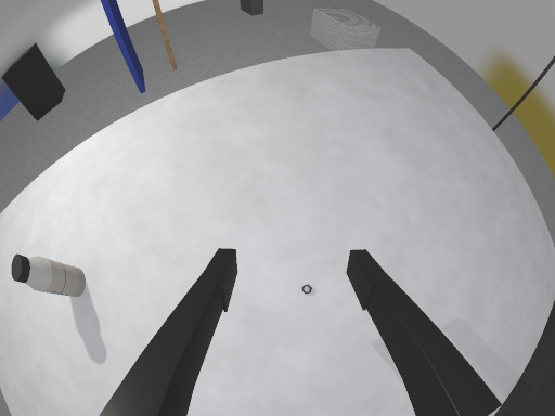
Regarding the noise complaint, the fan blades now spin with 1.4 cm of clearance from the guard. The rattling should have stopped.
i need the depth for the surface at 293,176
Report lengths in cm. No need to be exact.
29 cm

